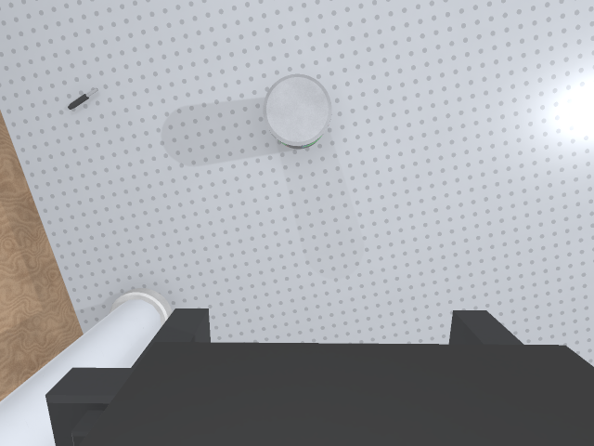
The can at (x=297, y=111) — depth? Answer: 35.7 cm
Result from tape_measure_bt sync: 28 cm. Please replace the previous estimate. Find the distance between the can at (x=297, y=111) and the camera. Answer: 28 cm
